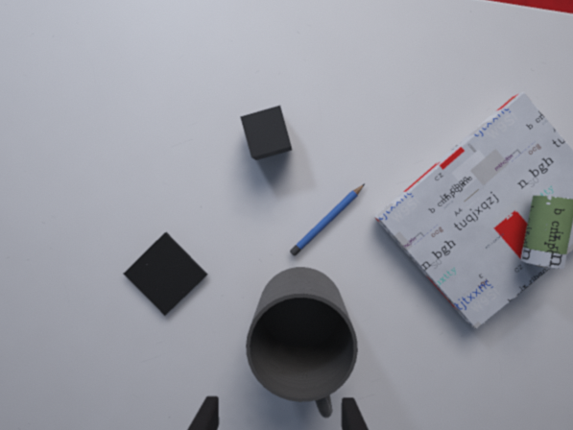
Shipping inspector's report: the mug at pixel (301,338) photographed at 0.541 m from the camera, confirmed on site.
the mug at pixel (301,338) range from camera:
0.541 m.
